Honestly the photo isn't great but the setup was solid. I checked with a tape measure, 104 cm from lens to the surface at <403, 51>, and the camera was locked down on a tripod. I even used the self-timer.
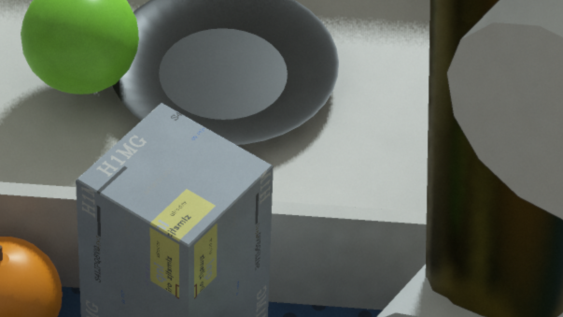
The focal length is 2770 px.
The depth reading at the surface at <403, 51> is 104 cm.
